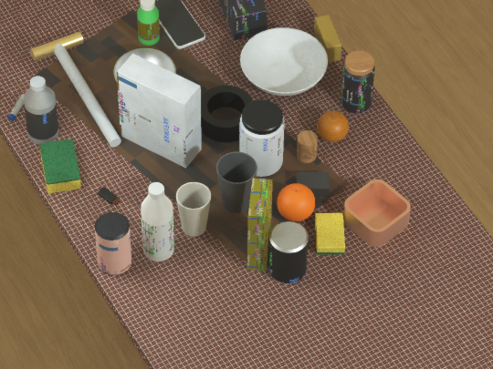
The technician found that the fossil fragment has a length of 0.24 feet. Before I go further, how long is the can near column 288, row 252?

0.4 feet

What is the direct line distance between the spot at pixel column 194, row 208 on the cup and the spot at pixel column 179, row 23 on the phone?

1.7 feet

